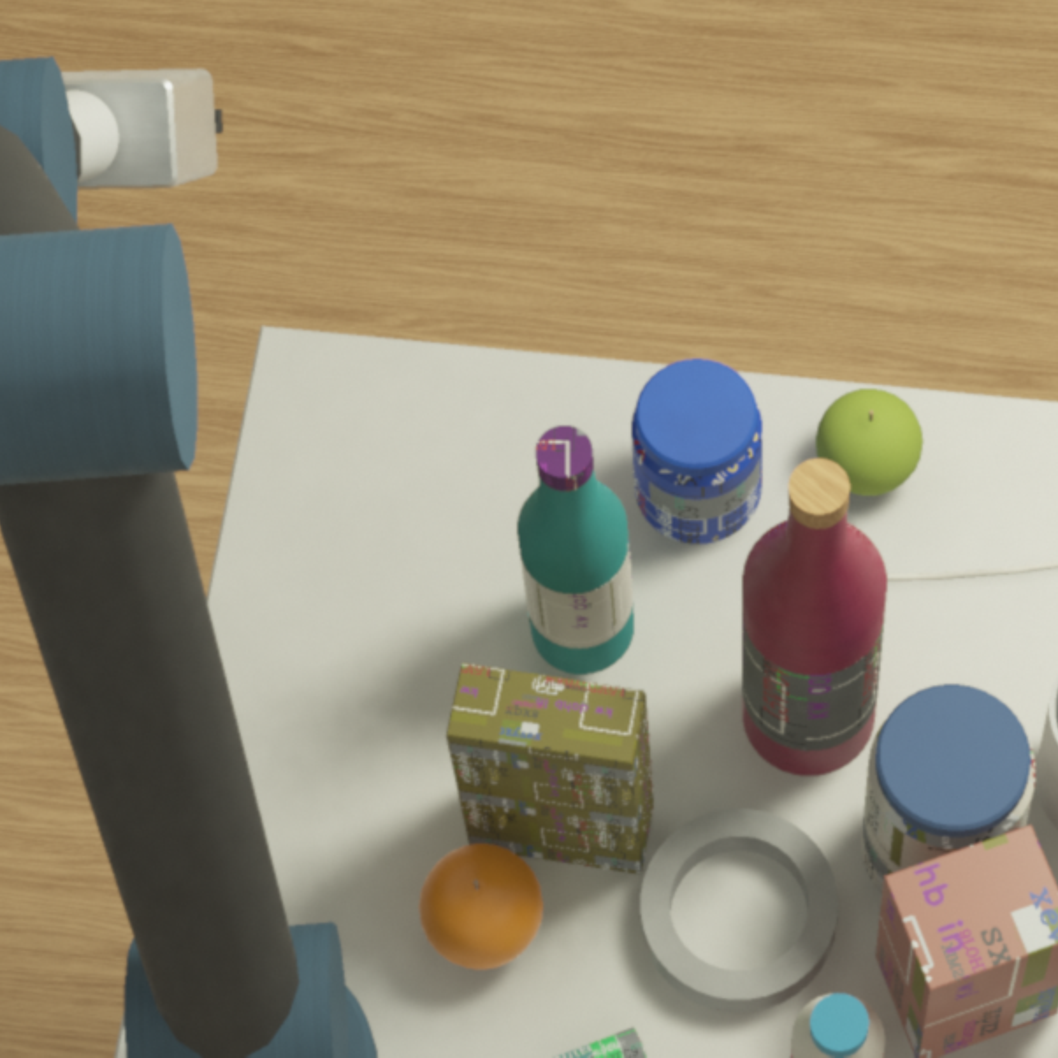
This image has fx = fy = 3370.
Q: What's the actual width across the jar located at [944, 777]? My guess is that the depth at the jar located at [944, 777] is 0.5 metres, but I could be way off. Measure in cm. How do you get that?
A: Depth ≈ 175.7 cm
Opposite edges: (864, 809), (1025, 733)
Size in the image = √((1025 − 864)² + (809 − 733)²) = 178 px
True size = depth × size in the image / focal length = 175.7 × 178 / 3370 = 9.3 cm
